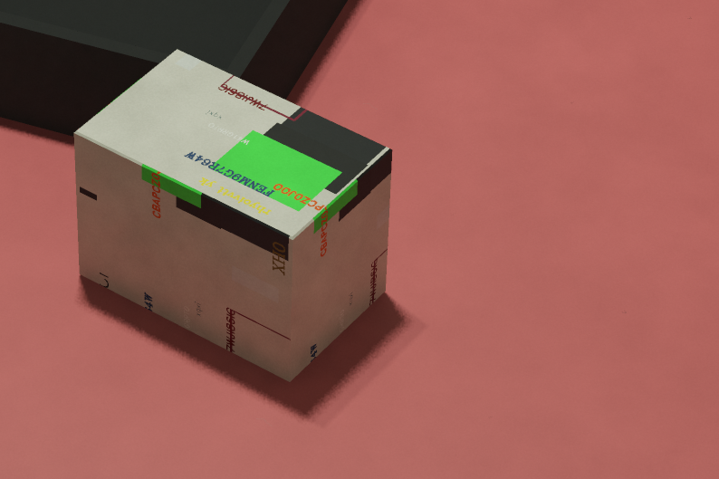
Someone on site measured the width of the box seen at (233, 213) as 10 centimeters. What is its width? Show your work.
True size = 10.0 cm, as given
Answer: 10.0 cm
